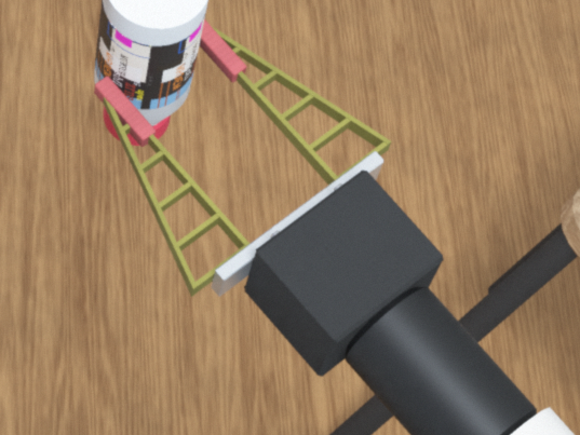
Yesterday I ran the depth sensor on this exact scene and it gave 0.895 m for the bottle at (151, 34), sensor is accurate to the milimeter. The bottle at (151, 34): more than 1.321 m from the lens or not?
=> no
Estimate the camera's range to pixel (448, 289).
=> 2.547 m
